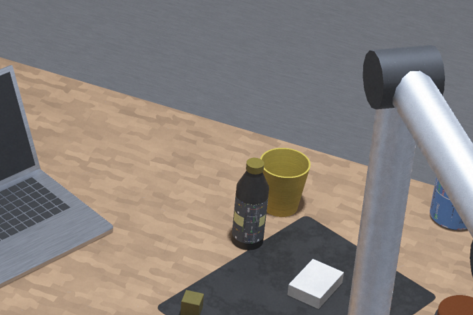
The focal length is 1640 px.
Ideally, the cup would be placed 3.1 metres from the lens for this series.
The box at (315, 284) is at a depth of 2.7 metres.
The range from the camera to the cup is 2.8 metres.
